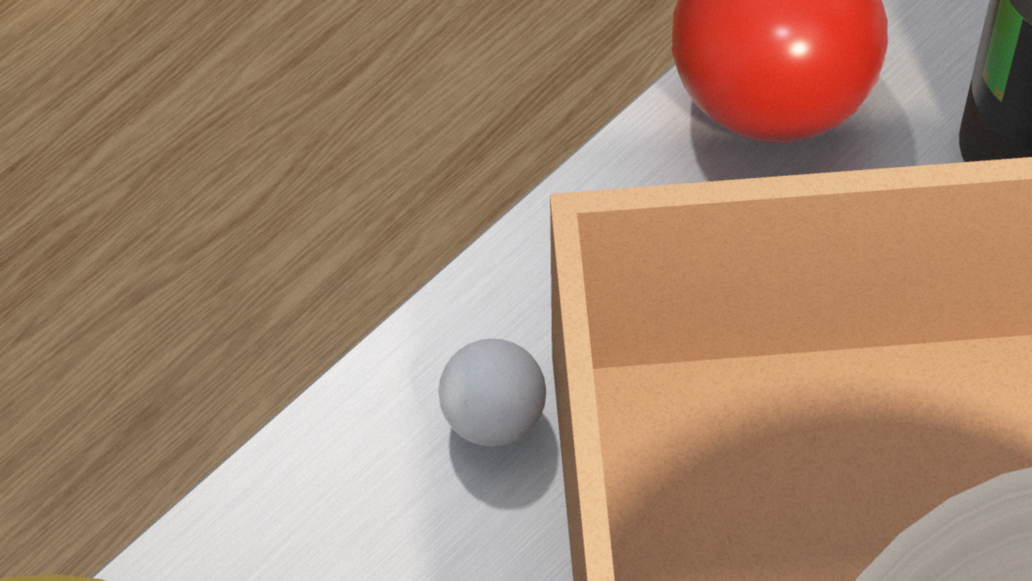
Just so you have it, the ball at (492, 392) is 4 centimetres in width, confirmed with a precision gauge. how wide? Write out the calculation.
Real size = 4.0 cm (as stated)
No estimate is needed, so the answer is 4.0 cm.
